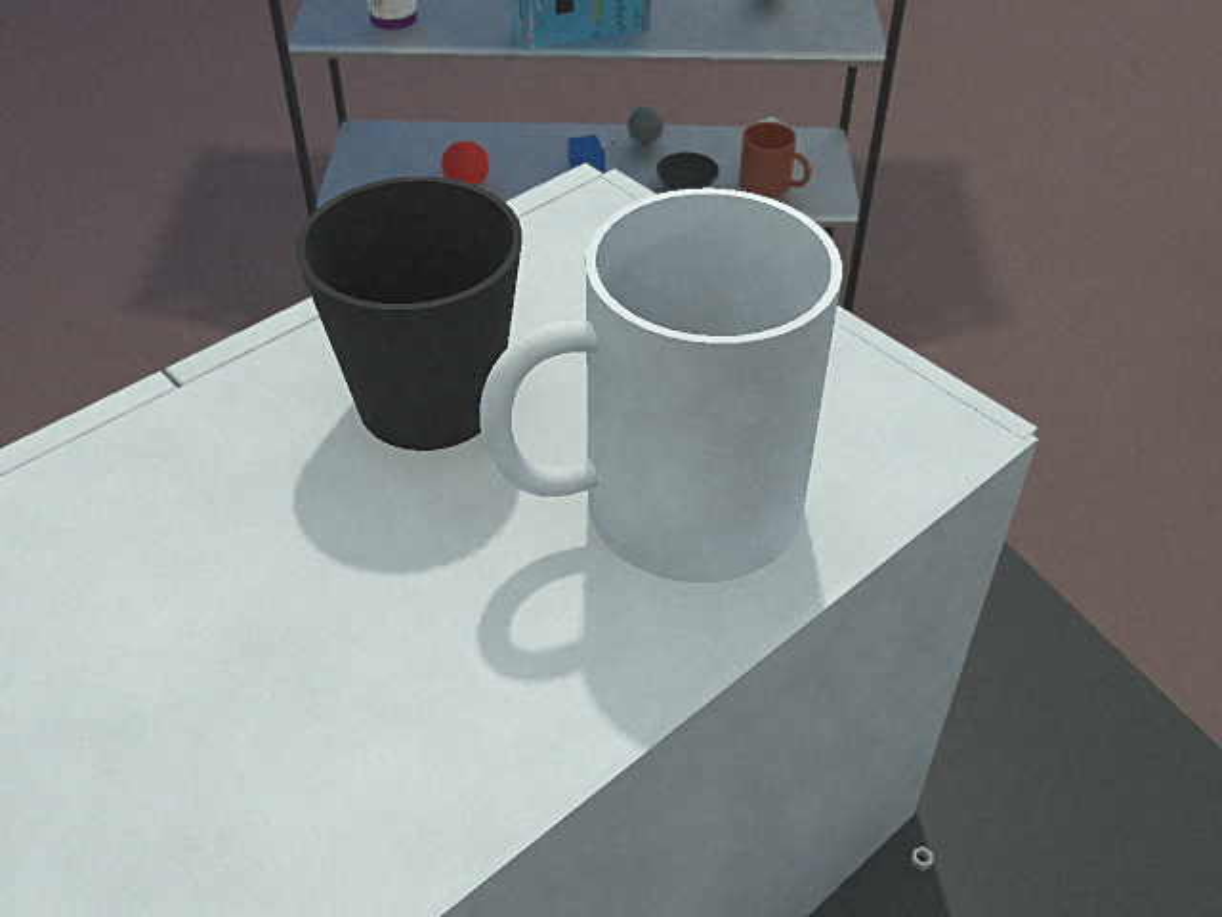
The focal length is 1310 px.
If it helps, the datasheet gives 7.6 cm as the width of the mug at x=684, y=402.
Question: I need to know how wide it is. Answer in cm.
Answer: 7.6 centimetres

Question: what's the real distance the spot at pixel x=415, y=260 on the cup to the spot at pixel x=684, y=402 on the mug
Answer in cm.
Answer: 12.1 centimetres

